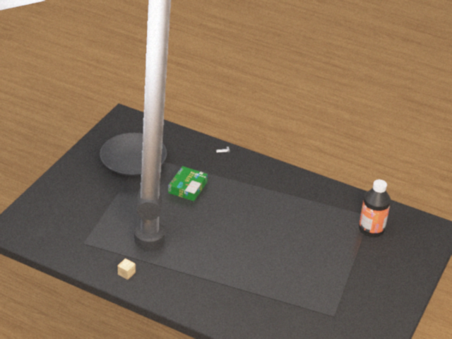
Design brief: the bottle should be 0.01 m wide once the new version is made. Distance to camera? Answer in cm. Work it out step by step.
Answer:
Real size ≈ 6.1 cm
Edges: (362, 206), (388, 210)
Size in the image = √((388 − 362)² + (210 − 206)²) = 26 px
Focal length ≈ 960 px
Depth = focal length × real size / size in the image = 960 × 6.1 / 26 = 225.2 cm
